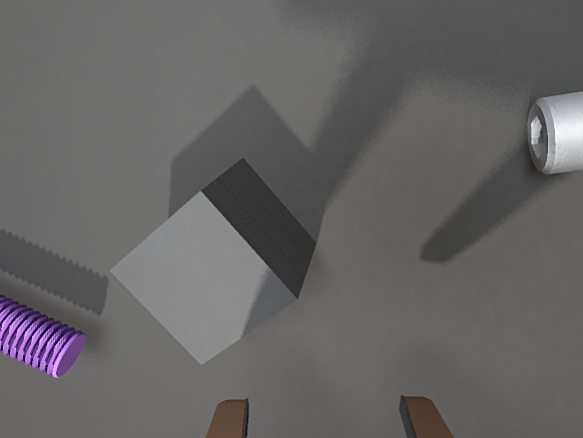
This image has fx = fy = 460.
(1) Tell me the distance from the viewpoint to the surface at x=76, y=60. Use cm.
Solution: The surface at x=76, y=60 is at a depth of 13.6 cm.
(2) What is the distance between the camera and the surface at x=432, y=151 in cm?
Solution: The camera sees the surface at x=432, y=151 at a depth of 12.6 cm.
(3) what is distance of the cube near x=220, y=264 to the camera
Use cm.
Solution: The cube near x=220, y=264 is at a depth of 11.1 cm.
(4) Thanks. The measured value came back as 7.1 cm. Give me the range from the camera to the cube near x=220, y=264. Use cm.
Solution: The cube near x=220, y=264 has a depth from the camera of 7.1 cm.
